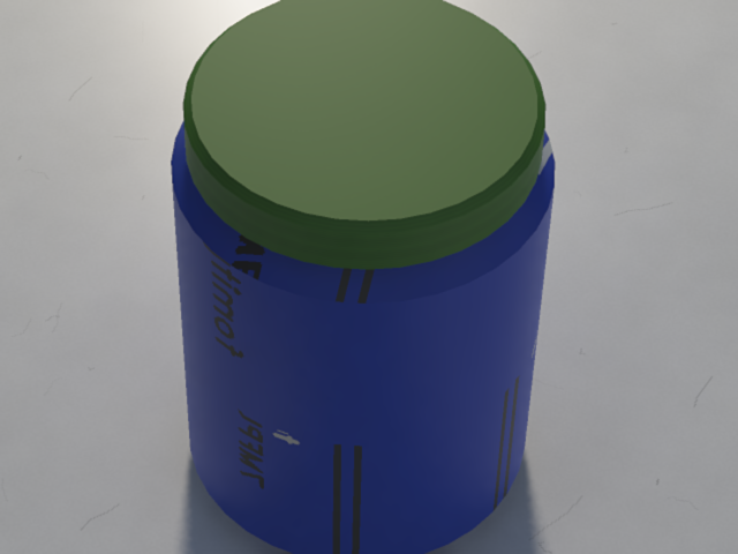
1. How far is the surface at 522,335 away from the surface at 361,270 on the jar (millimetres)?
58 mm.
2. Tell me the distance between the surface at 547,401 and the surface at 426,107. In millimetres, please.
130 mm.
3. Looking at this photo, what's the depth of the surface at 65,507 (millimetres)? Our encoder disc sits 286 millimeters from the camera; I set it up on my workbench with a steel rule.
555 mm.
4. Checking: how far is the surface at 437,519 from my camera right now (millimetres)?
532 mm.
